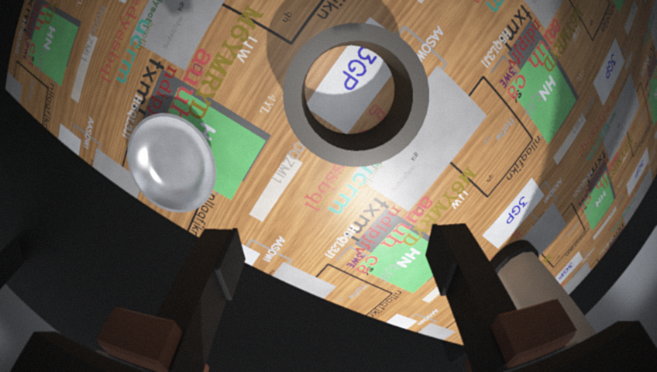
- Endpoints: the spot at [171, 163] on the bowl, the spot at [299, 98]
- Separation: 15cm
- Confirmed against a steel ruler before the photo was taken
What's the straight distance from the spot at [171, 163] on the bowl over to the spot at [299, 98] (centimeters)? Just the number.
15
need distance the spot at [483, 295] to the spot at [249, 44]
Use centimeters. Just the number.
23
